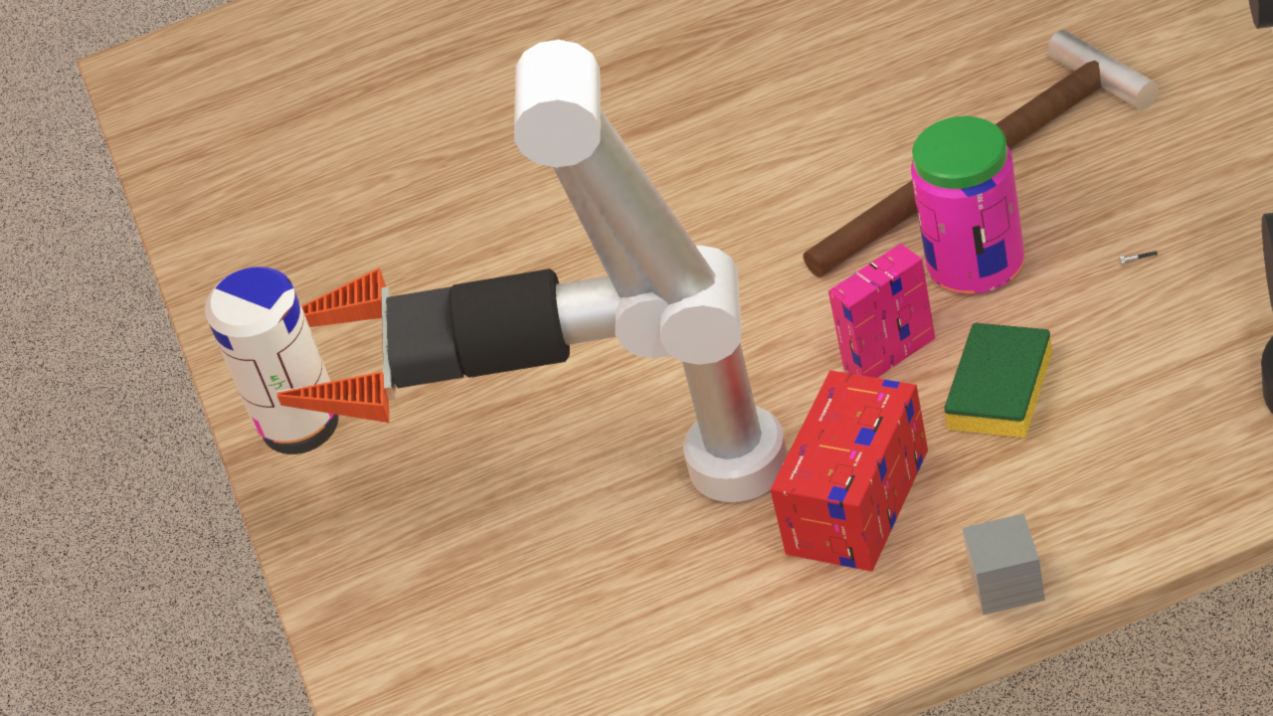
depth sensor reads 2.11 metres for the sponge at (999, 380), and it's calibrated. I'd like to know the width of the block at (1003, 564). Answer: 0.05 metres
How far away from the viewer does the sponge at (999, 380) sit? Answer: 2.11 metres
